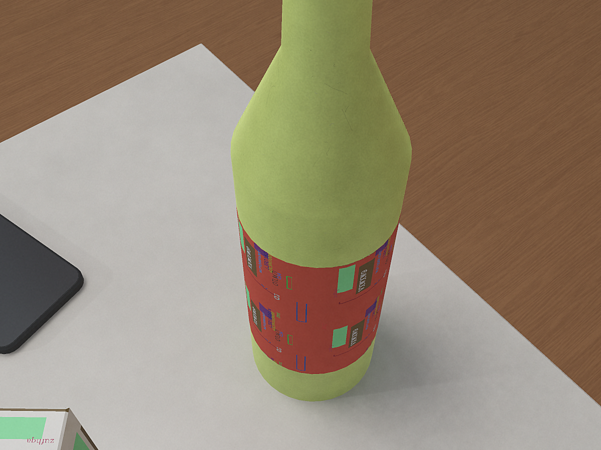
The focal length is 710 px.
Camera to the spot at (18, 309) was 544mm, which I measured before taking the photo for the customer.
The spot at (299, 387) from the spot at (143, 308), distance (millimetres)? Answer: Approx. 146mm.
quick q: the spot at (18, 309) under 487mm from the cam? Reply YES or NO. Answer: NO.
